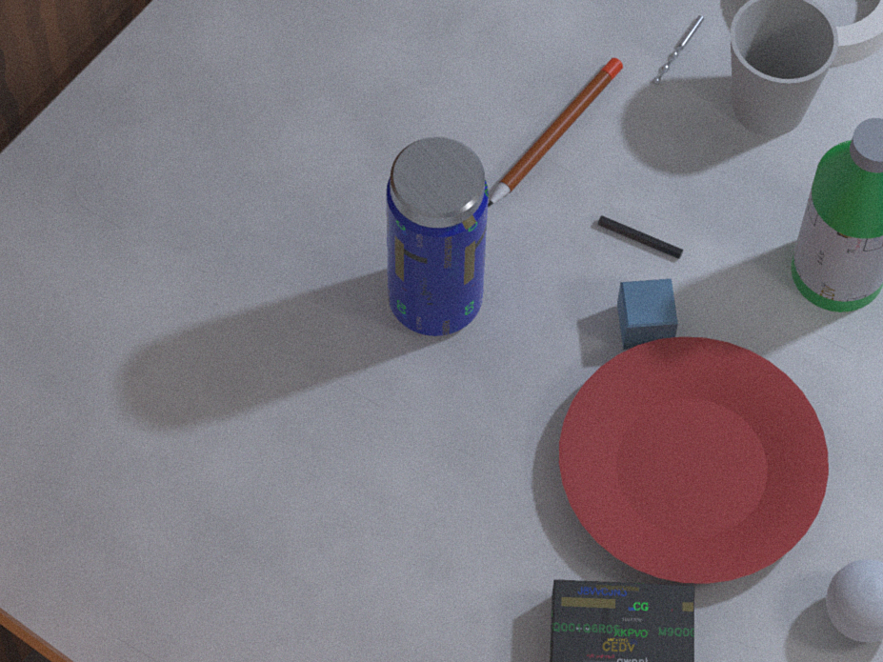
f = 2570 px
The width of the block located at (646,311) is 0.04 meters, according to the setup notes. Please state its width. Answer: The stated value is 0.04 meters.
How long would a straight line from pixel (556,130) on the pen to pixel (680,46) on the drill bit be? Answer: Straight line: 0.12 meters.
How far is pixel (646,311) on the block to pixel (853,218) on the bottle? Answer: 0.16 meters
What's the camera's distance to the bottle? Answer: 1.73 meters from the camera.
